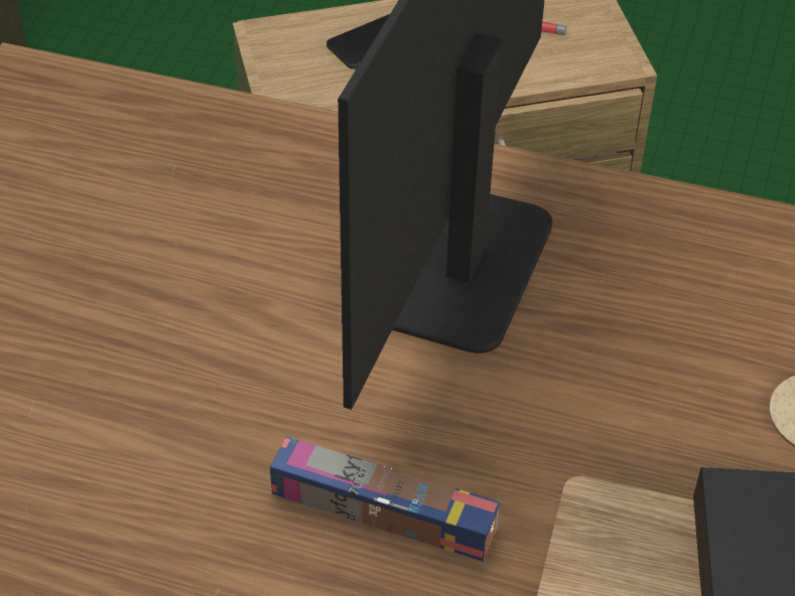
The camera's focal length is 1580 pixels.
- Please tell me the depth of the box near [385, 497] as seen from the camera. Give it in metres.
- approximately 1.4 m
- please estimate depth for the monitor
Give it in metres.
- approximately 1.45 m
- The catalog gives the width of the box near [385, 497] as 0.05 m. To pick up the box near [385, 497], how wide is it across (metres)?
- 0.05 m
